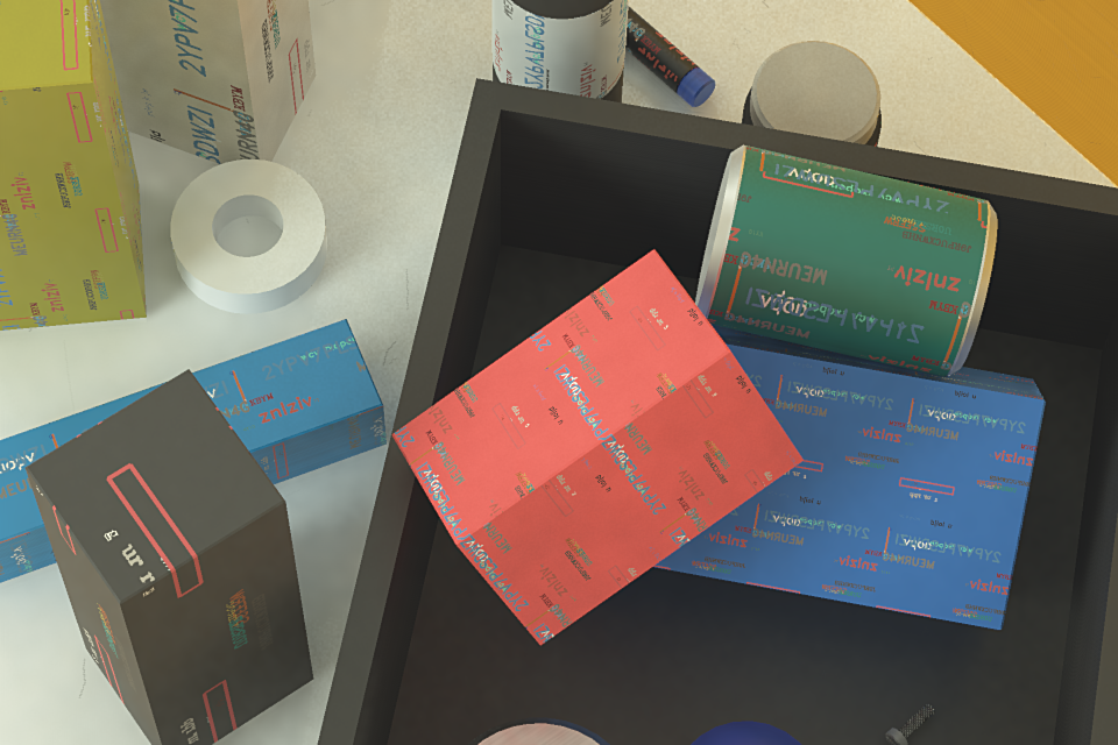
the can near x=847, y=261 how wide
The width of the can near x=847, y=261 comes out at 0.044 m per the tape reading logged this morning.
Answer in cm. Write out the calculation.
Actual size = 4.4 cm (from the question)
No estimate is needed, so the answer is 4.4 cm.
